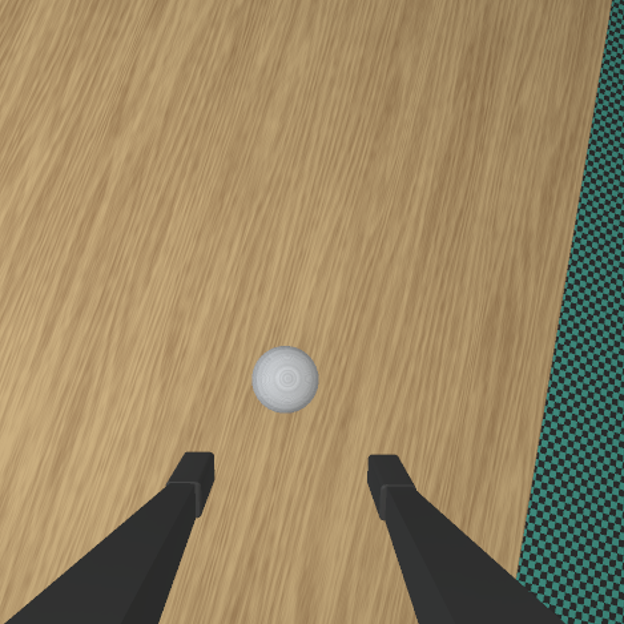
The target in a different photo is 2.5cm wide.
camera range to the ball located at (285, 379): 23.4cm.
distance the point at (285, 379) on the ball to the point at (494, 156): 24.8cm.
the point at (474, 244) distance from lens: 31.6cm.
